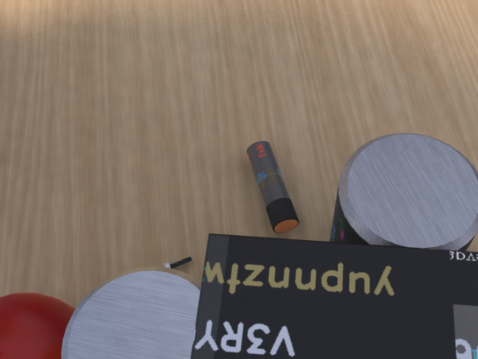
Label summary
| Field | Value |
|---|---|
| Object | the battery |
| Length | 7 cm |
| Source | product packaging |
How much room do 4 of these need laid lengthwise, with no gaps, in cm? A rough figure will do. 28 cm
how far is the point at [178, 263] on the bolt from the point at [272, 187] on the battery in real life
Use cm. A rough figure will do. 8 cm
